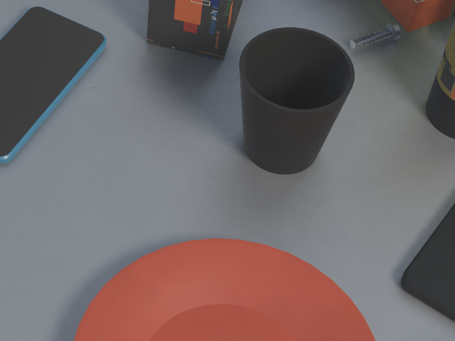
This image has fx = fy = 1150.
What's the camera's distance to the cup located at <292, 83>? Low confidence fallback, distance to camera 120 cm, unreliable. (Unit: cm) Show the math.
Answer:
Actual size ≈ 11.1 cm
Endpoints: (251, 160), (315, 31)
Apparent size = √((315 − 251)² + (160 − 31)²) = 144 px
Distance = focal length × actual size ÷ apparent size = 1150 × 11.1 ÷ 144 = 88.6 cm
